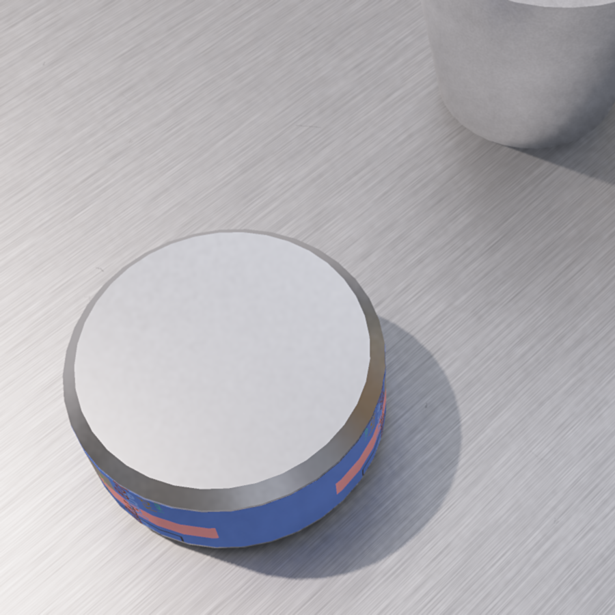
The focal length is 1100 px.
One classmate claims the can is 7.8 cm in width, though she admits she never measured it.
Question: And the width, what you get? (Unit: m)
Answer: 0.083

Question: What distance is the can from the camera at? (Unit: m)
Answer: 0.284

